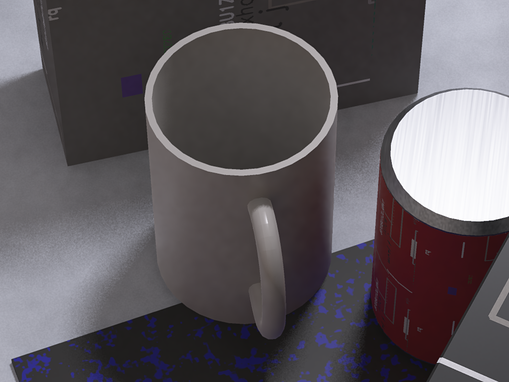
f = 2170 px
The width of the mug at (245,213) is 7.8 centimeters.
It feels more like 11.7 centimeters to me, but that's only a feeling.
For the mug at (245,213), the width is 7.8 centimeters.
